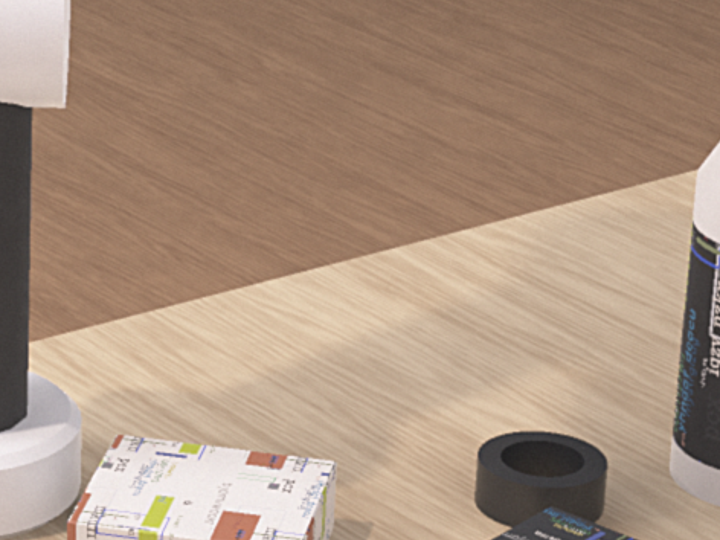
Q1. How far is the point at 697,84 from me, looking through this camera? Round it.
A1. approximately 373 cm

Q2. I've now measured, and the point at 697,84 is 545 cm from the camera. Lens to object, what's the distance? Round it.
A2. 545 cm

